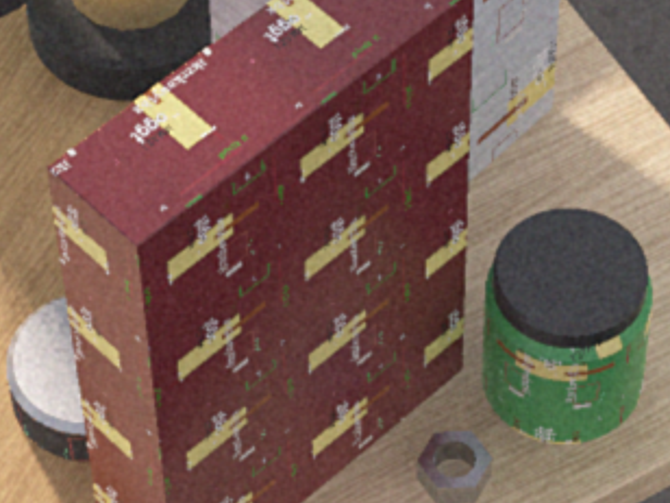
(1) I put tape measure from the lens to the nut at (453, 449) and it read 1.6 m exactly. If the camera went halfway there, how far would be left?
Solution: 0.8 m
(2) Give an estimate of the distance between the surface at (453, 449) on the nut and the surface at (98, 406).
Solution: approximately 0.21 m
